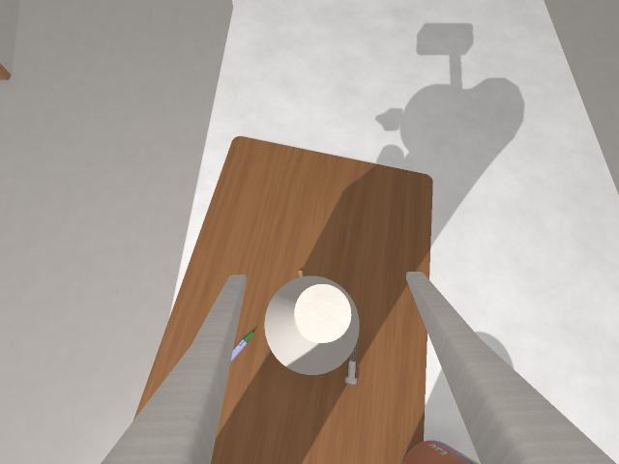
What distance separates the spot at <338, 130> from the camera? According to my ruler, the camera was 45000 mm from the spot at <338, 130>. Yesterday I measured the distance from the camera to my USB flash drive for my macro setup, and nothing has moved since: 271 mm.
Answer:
It looks closer to 468 mm, so I'd double-check that 45000 mm.
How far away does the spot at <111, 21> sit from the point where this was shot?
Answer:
1655 mm
